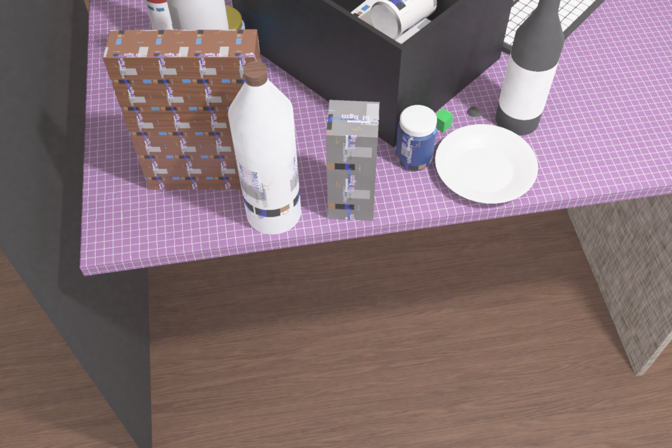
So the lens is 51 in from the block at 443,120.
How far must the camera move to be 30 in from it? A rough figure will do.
That comes to 21 in.

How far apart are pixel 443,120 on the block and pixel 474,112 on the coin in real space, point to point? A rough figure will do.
I get 3 in.

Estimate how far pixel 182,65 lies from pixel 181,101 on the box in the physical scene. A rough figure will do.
It comes to 3 in.

